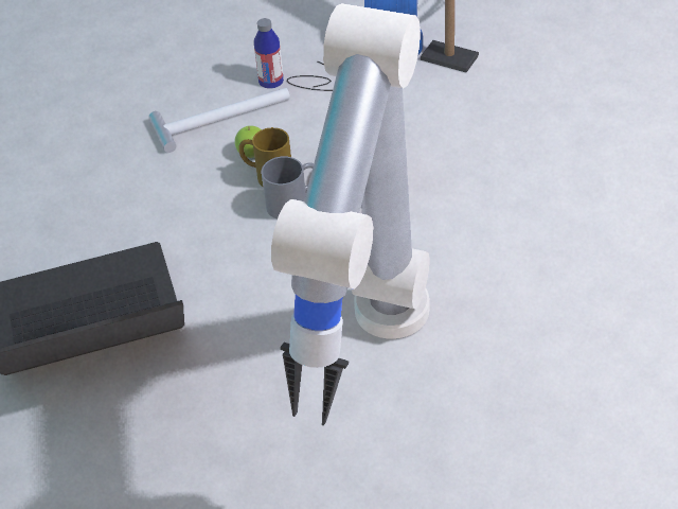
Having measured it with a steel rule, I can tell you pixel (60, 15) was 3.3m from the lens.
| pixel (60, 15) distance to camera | 3.3m |
